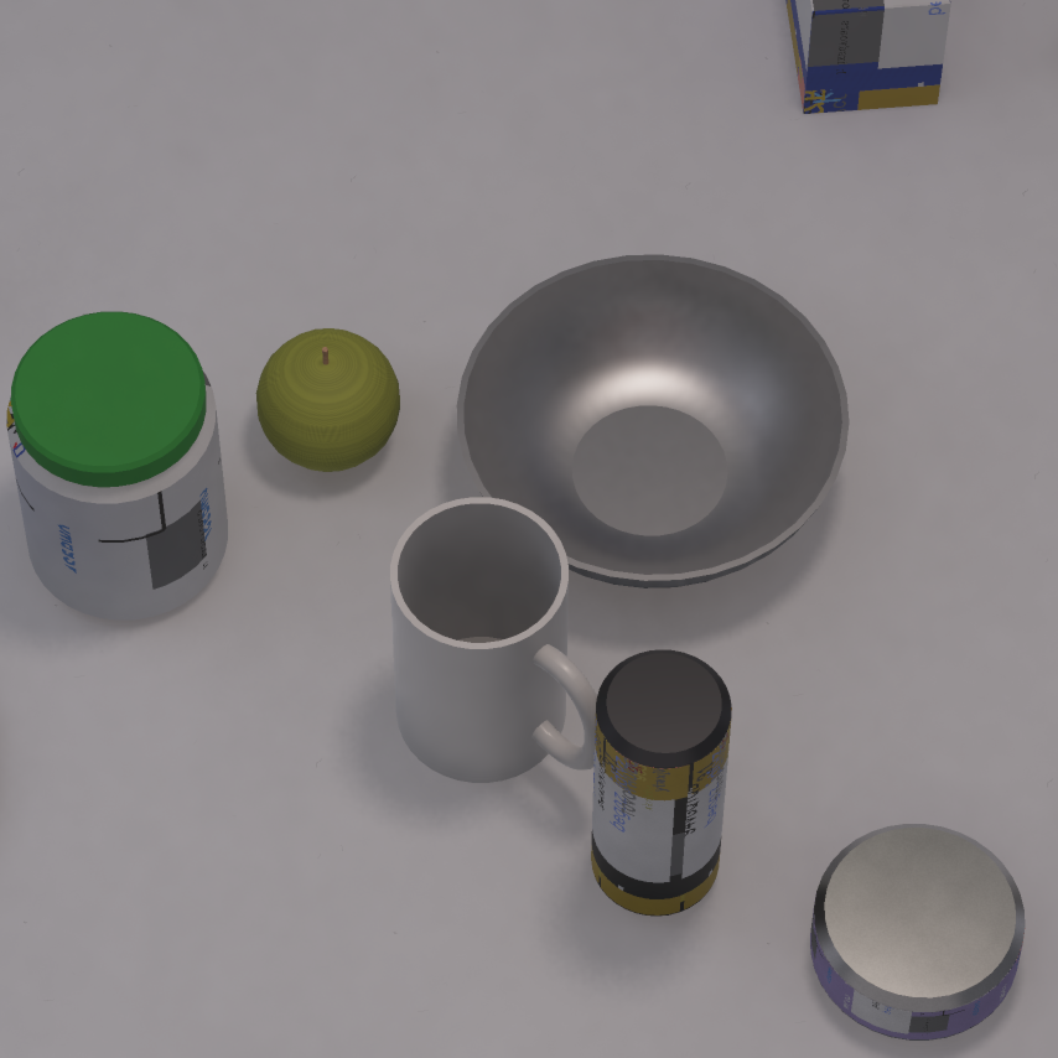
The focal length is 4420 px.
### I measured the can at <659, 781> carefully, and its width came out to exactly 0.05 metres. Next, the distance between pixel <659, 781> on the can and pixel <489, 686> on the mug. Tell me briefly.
0.1 metres

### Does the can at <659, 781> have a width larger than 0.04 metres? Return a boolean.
true

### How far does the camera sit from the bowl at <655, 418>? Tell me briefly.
1.88 metres from the camera.

